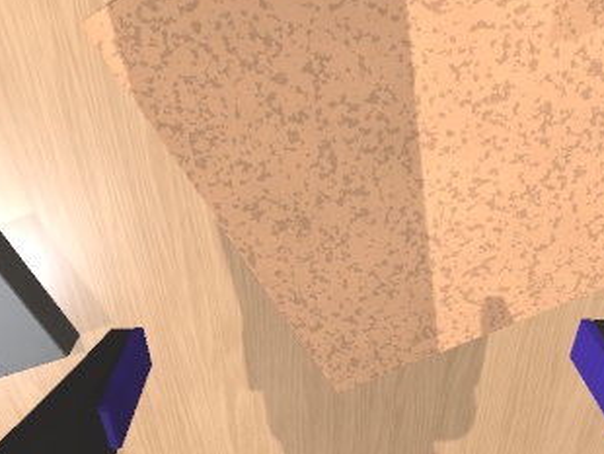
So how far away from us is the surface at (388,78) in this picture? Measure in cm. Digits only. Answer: 18.9
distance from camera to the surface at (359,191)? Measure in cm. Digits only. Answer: 20.7
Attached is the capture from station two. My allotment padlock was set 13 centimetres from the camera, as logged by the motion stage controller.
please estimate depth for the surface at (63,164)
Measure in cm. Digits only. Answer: 28.3
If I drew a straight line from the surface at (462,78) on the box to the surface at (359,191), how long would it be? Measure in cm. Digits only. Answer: 5.2
